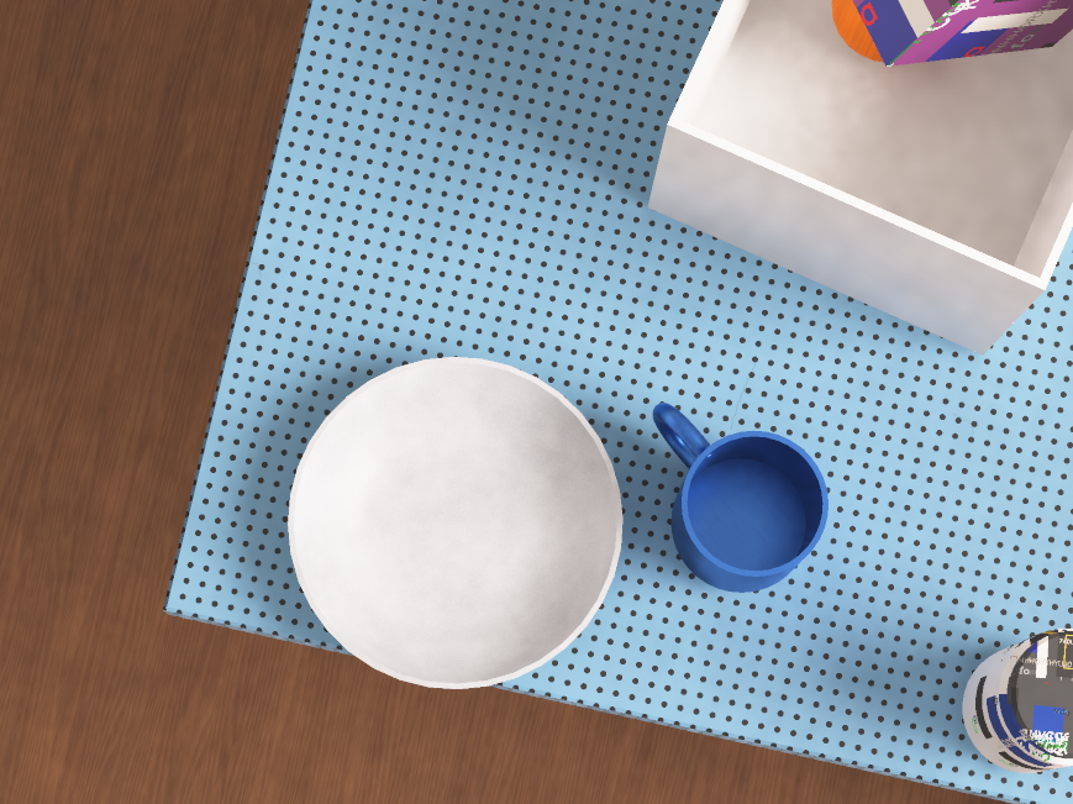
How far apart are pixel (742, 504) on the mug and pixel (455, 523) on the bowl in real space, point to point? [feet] 0.5 ft
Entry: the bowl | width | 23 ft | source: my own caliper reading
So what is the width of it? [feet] About 0.6 ft, going by the photo. Is 23 ft a typo?
